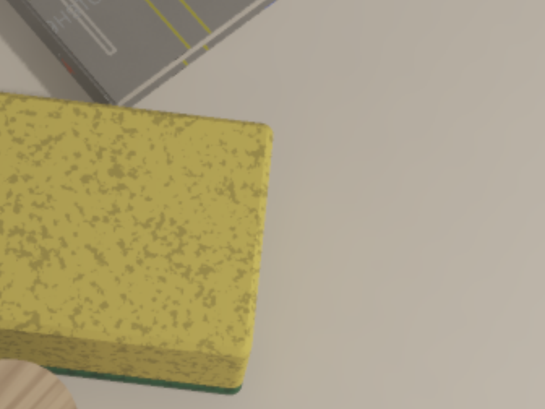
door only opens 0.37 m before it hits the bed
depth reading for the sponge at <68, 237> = 0.8 m.
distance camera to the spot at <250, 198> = 0.81 m.
